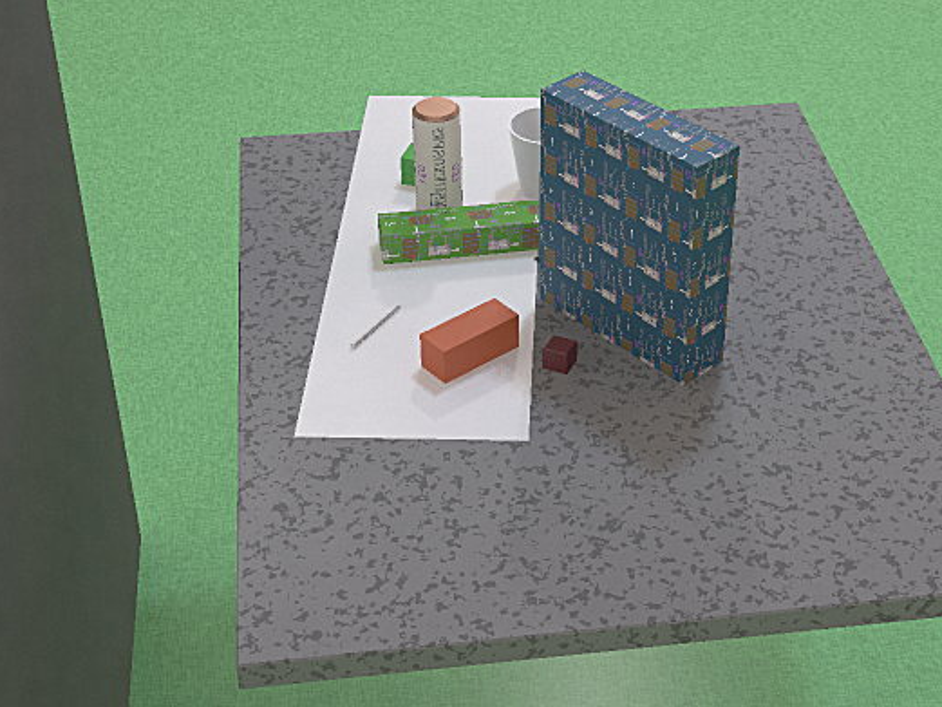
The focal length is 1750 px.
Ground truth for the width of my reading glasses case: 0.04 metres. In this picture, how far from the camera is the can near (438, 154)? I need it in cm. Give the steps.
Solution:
Real size: about 5.0 cm
Opposite edges: (415, 154), (460, 152)
Size in the image = sqrt((460 - 415)^2 + (154 - 152)^2) = 45 px
Distance from the camera = focal length * real size / size in the image = 1750 * 5.0 / 45 = 194.4 cm
